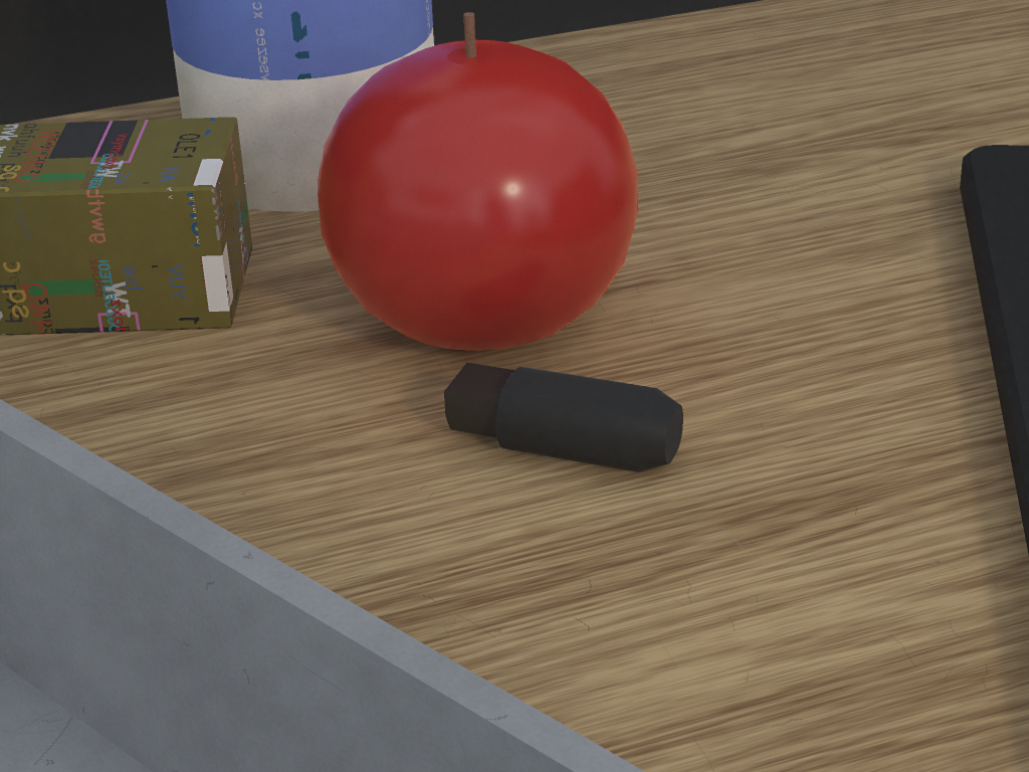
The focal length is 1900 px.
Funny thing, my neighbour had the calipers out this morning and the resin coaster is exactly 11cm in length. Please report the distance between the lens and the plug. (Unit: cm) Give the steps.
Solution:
Real size ≈ 5.4 cm
Edges: (444, 397), (681, 435)
Size in the image = √((681 - 444)² + (435 - 397)²) = 240 px
Depth = focal length · real size / size in the image = 1900 · 5.4 / 240 = 42.8 cm
